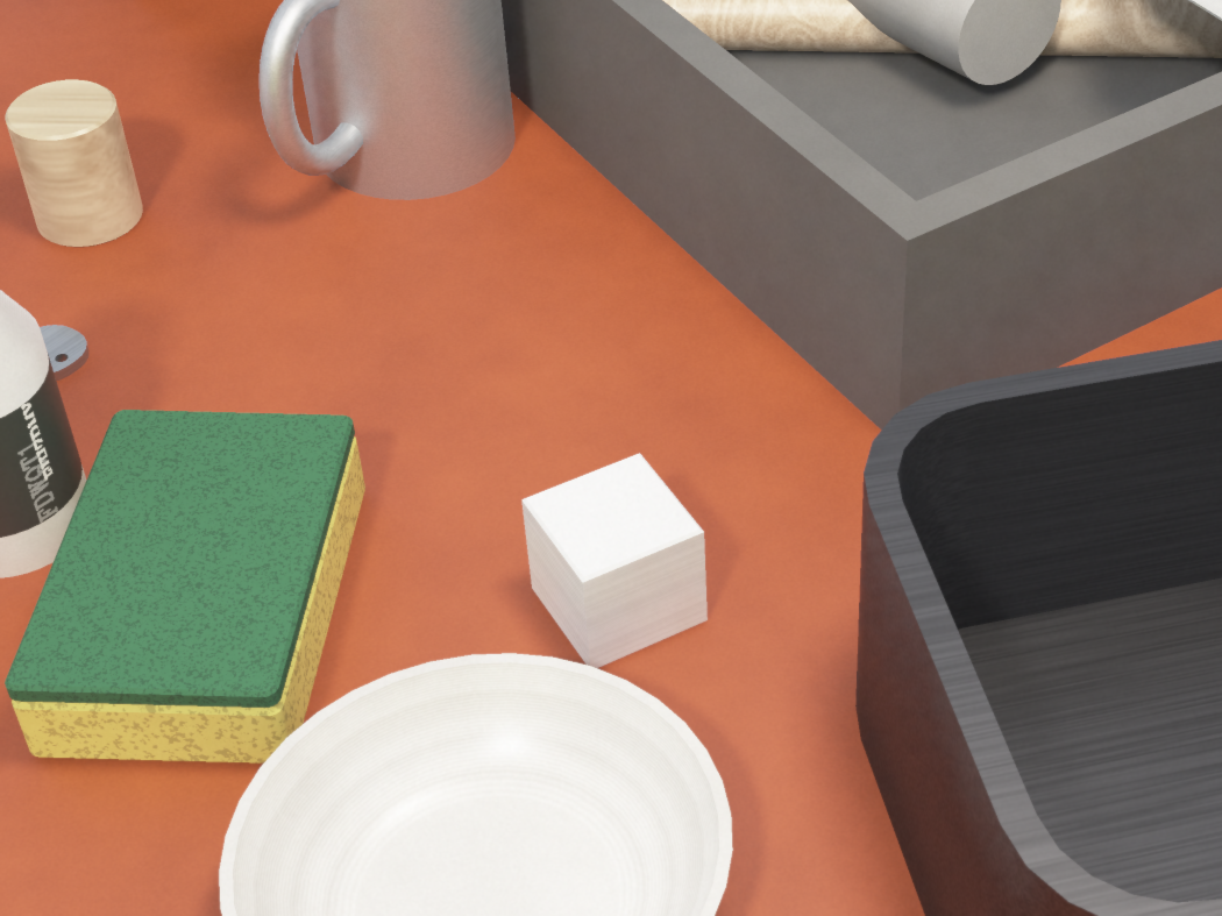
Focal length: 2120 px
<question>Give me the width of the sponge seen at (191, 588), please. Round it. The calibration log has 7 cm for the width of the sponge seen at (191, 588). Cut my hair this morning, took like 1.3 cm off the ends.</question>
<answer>7 cm</answer>
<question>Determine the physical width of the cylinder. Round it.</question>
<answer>3 cm</answer>
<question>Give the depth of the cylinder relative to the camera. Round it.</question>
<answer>66 cm</answer>
